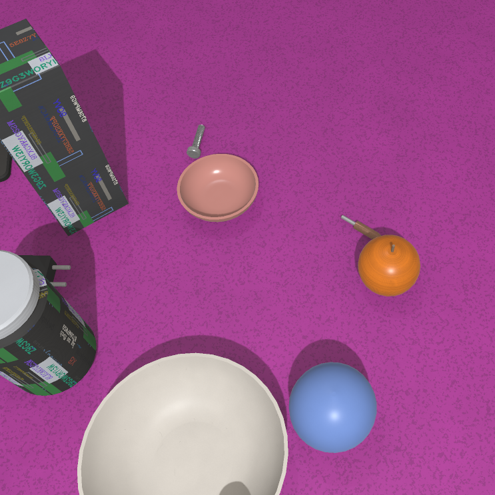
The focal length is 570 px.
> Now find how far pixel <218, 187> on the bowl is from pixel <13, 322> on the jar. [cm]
About 27.5cm.
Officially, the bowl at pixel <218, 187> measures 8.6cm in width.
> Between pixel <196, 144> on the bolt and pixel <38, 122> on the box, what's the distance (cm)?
About 19.6cm.
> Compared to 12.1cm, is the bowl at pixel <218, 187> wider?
No.
